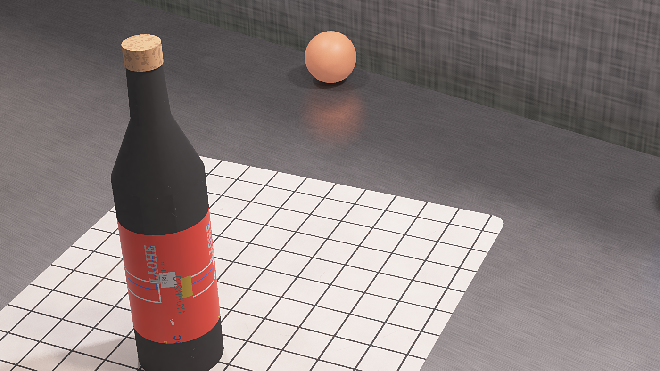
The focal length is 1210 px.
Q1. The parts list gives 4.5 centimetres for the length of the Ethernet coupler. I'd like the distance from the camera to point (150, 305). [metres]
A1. 1.008 metres

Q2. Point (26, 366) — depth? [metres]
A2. 1.068 metres

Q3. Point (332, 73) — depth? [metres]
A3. 1.488 metres

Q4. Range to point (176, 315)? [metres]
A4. 1.011 metres

